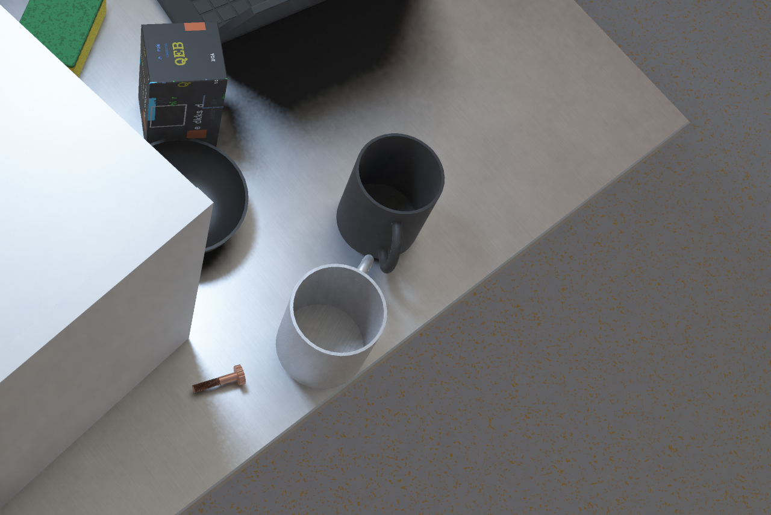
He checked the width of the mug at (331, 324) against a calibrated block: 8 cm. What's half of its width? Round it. 4 cm
